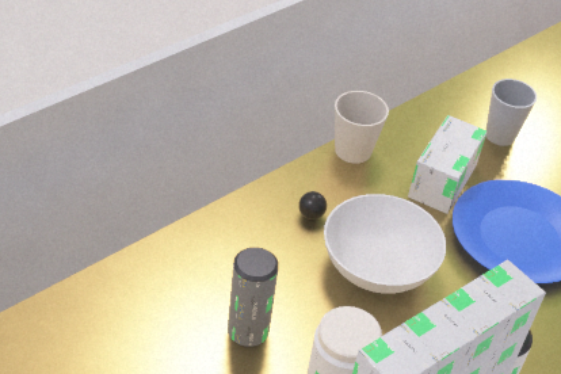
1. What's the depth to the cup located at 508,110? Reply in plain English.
Relative to the camera, the cup located at 508,110 sits at a depth of 1.507 meters.
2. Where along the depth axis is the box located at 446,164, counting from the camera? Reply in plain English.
The camera is separated from the box located at 446,164 by 1.417 meters.
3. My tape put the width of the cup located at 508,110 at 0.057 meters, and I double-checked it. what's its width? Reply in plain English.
The true width of the cup located at 508,110 is 0.057 meters.
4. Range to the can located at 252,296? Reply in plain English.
Along the camera's viewing axis, the can located at 252,296 is 1.106 meters out.
